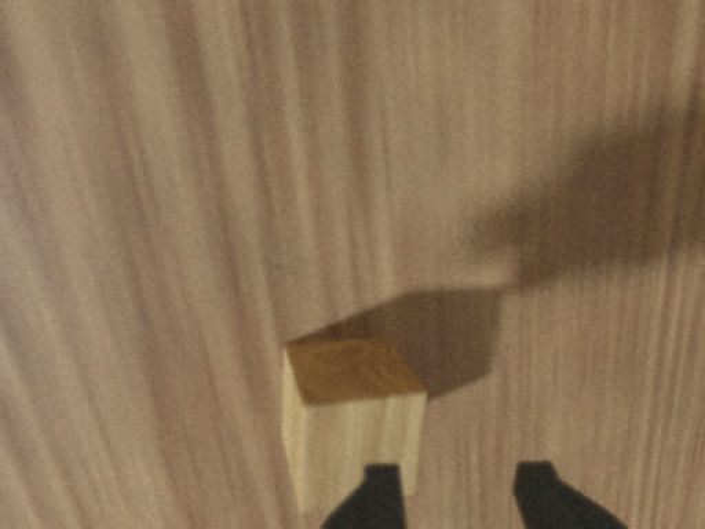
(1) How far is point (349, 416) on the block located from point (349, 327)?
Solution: About 2.6 cm apart.
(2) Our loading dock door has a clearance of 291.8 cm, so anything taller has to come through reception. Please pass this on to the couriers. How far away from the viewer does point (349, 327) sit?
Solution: Its depth is about 12 cm.
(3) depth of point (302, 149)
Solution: 10.4 cm, roughly.
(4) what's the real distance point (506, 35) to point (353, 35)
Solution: Straight line: 3.3 cm.
